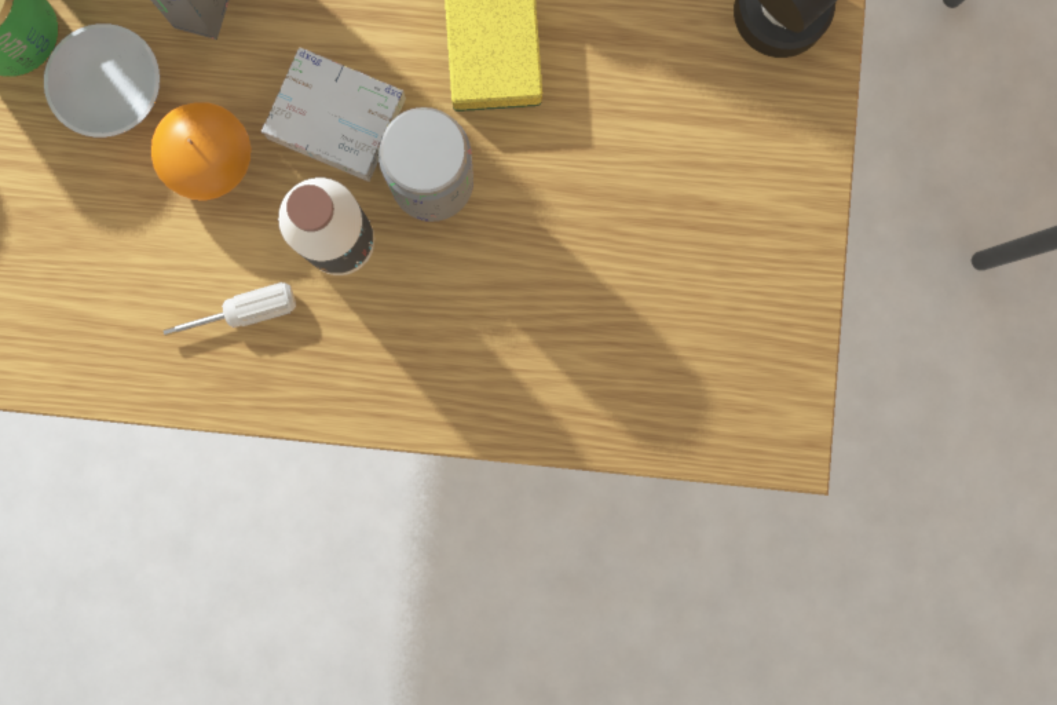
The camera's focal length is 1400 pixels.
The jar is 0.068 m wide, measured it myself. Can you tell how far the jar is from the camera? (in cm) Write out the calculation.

True span ≈ 6.8 cm (given)
Edge pixels: (388, 182), (469, 145)
Span in the image = √((469 - 388)² + (182 - 145)²) = 89 px
Depth = focal length × true span / span in the image = 1400 × 6.8 / 89 = 107.0 cm
